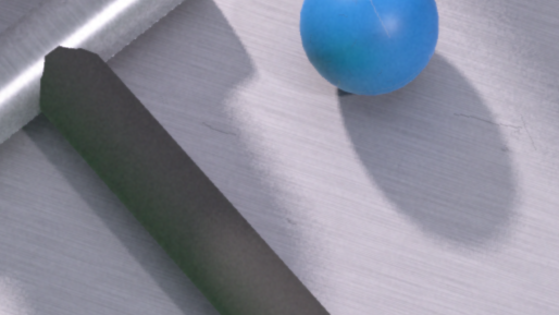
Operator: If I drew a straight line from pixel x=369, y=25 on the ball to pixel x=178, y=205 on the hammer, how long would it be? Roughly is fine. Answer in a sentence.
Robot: As the crow flies, pixel x=369, y=25 on the ball to pixel x=178, y=205 on the hammer is 3 inches.
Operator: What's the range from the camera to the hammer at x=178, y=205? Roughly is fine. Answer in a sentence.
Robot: The hammer at x=178, y=205 has a depth from the camera of 42 inches.
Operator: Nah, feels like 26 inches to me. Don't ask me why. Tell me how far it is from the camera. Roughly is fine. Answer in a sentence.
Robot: Relative to the camera, the hammer at x=178, y=205 sits at a depth of 42 inches.
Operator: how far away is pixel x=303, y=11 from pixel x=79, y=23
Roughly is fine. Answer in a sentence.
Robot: As the crow flies, pixel x=79, y=23 to pixel x=303, y=11 is 3 inches.
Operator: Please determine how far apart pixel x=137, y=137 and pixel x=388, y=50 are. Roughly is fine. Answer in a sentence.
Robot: In the real scene, pixel x=137, y=137 and pixel x=388, y=50 are separated by 3 inches, point to point.
